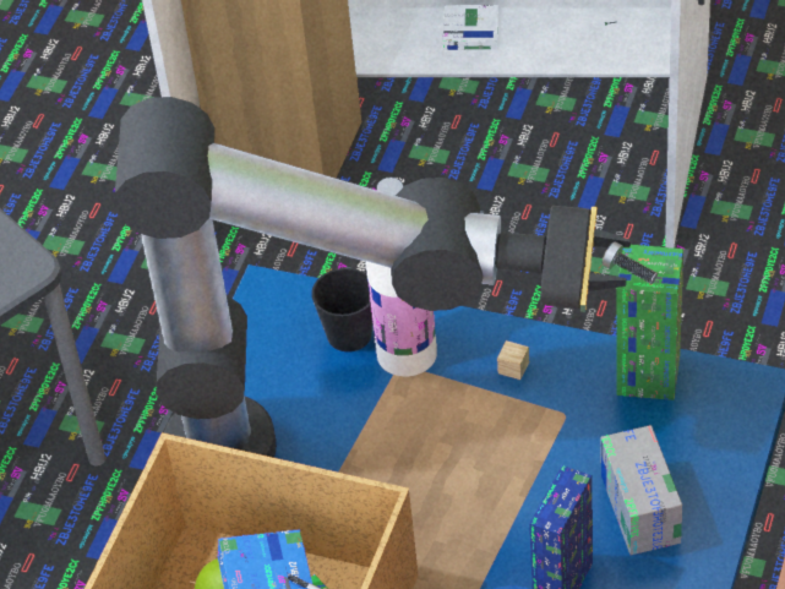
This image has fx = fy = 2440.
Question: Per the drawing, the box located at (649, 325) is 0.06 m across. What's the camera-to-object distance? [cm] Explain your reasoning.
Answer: Actual size = 6.0 cm, as given
Opposite edges: (617, 321), (680, 323)
Apparent size = √((680 - 617)² + (323 - 321)²) = 63 px
Distance from the camera = focal length · actual size / apparent size = 2440 · 6.0 / 63 = 232.4 cm
